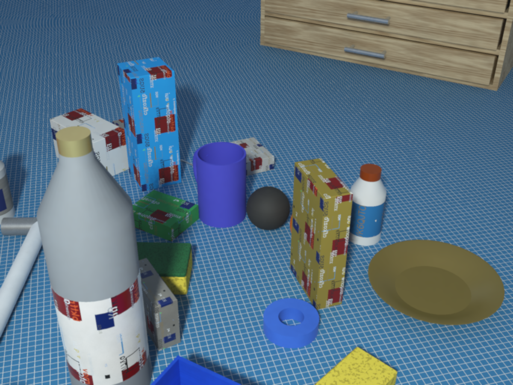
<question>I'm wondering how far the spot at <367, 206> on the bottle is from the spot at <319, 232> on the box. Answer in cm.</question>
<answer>16.9 cm.</answer>
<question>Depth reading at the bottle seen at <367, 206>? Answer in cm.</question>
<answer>90.9 cm.</answer>
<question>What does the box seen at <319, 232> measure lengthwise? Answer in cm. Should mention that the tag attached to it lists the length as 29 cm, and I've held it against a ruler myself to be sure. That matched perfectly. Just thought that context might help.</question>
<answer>29 cm.</answer>
